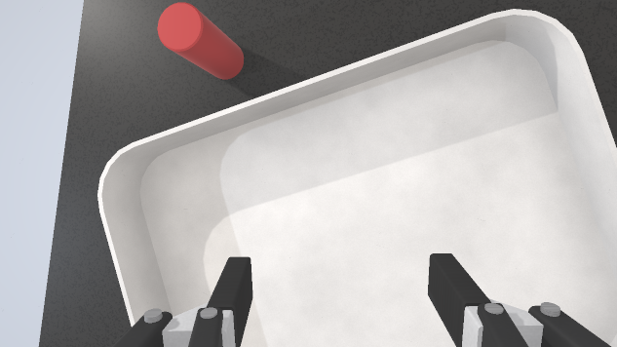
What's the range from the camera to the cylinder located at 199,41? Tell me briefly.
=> Looks like 24.2 cm.
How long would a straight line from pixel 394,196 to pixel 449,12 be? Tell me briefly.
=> Somewhere around 13.6 cm.
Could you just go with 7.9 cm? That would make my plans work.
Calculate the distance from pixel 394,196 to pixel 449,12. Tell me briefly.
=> Looks like 13.6 cm.
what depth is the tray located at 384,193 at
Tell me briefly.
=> Roughly 29 cm from the viewpoint.
